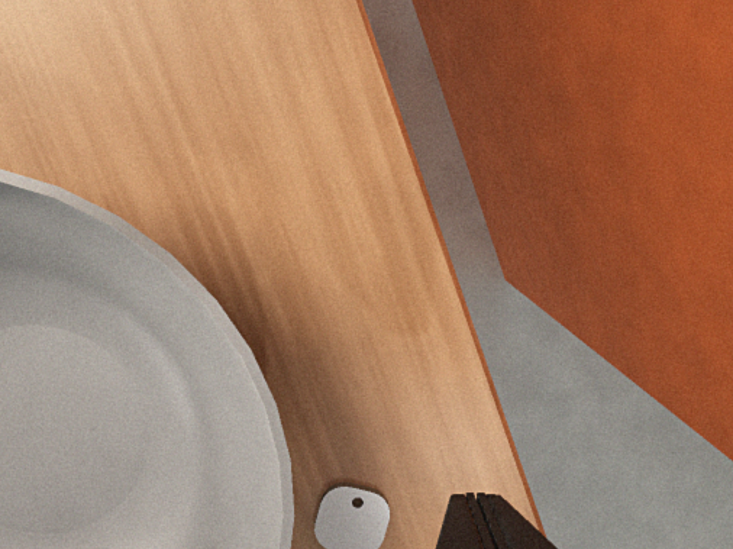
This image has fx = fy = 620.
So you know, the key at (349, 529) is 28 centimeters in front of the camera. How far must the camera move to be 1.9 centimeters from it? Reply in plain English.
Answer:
That comes to 26.1 centimeters.
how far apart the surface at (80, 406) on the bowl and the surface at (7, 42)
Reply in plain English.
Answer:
The straight-line distance between the surface at (80, 406) on the bowl and the surface at (7, 42) is 15.2 centimeters.
